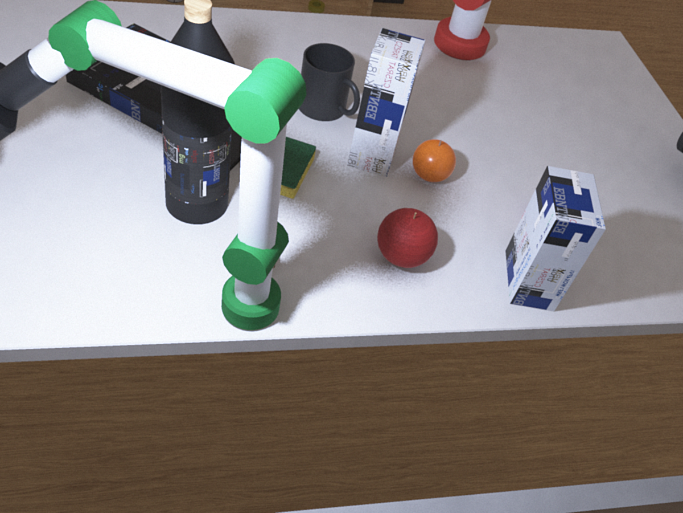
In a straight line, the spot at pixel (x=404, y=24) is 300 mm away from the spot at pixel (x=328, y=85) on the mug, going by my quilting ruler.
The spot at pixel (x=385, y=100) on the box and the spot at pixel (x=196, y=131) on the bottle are 228 mm apart.
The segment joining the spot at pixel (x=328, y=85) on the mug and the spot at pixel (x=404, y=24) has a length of 300 mm.
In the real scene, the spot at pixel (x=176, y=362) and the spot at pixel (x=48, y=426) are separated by 260 mm, point to point.
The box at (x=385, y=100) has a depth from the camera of 805 mm.
